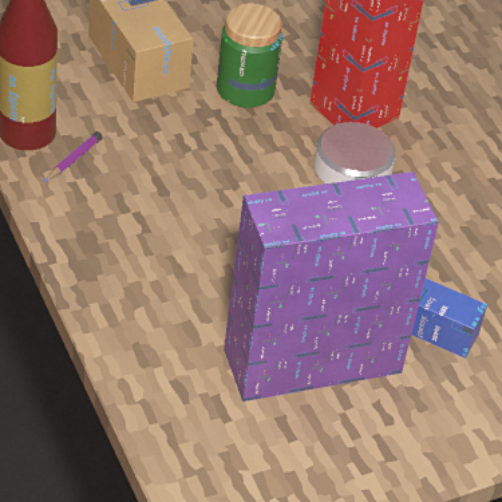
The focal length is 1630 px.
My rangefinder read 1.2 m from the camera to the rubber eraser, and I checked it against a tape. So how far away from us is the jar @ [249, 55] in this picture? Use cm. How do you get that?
True span ≈ 6.5 cm
Opposite edges: (219, 51), (279, 59)
Apparent span = sqrt((279 - 219)^2 + (59 - 51)^2) = 61 px
Depth = focal length * true span / apparent span = 1630 * 6.5 / 61 = 173.7 cm
